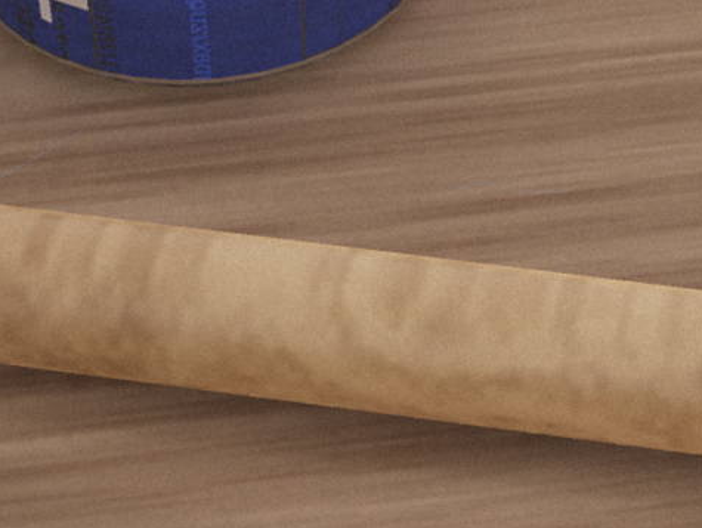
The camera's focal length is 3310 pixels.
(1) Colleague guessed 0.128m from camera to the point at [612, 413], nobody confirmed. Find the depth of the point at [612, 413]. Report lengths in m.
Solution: 0.496m
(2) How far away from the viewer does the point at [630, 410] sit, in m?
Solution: 0.495m
